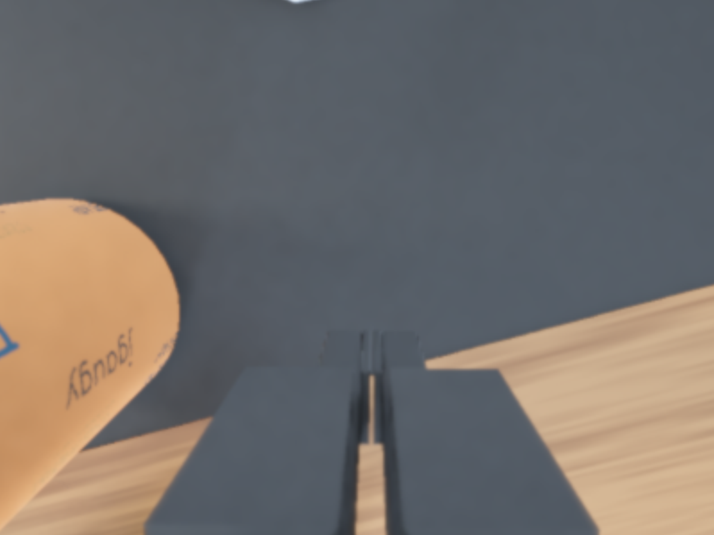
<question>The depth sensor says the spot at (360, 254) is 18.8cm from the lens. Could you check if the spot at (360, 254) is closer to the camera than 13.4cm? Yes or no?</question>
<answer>no</answer>
